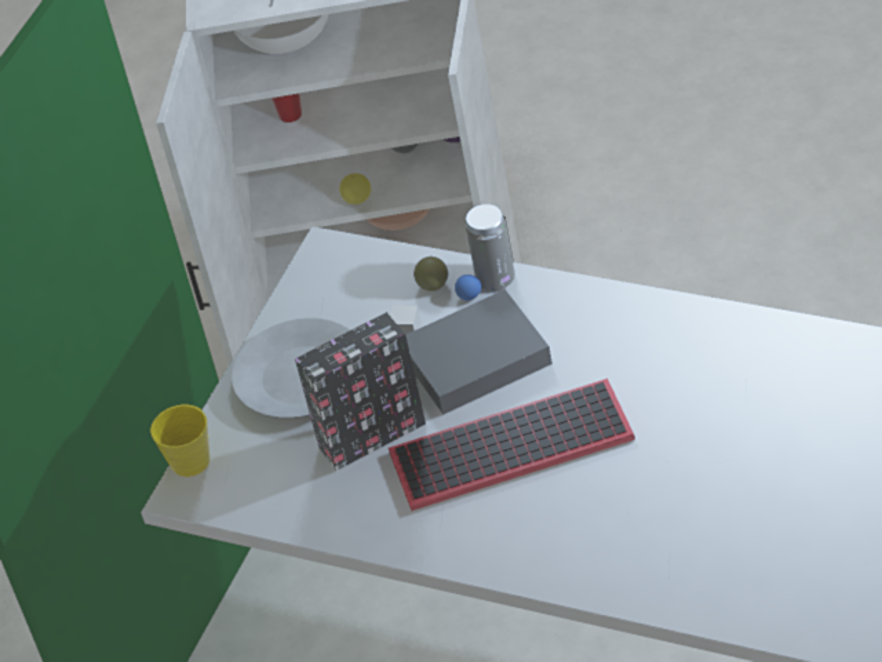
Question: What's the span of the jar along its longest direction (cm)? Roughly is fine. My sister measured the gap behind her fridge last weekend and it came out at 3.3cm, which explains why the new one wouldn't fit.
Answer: Along its longest axis, the jar measures 14cm.

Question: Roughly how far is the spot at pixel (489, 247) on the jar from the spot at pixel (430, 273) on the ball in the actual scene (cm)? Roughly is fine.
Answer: The straight-line distance between the spot at pixel (489, 247) on the jar and the spot at pixel (430, 273) on the ball is 12cm.

